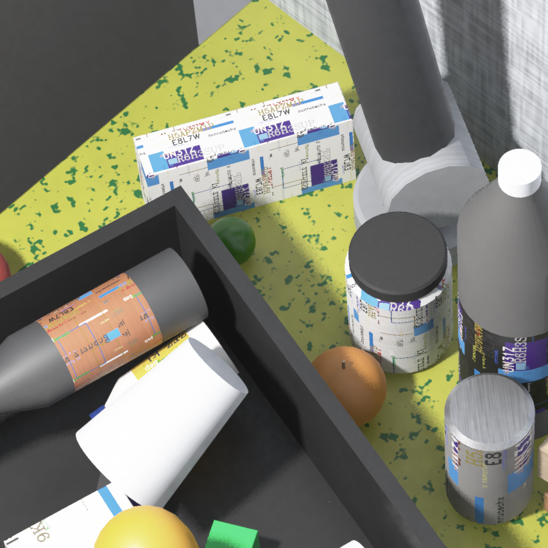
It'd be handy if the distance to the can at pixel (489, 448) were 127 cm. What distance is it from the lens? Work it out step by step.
True size ≈ 6.5 cm
Edges: (445, 448), (533, 448)
Size in the image = 533 - 445 = 88 px
Focal length ≈ 3220 px
Distance = focal length · true size / size in the image = 3220 · 6.5 / 88 = 237.8 cm
